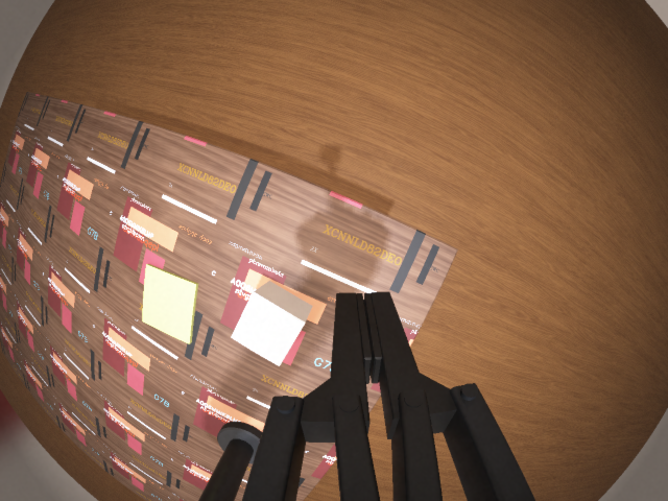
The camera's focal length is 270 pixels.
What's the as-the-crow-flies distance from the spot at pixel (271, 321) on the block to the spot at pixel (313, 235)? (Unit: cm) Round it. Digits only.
12
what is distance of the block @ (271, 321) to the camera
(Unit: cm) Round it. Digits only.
28
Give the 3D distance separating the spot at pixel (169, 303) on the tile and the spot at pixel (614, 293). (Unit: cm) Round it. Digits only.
203
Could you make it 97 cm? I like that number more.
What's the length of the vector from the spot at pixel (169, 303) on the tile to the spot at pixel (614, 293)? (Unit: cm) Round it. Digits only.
203
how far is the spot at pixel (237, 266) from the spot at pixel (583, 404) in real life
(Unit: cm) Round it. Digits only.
219
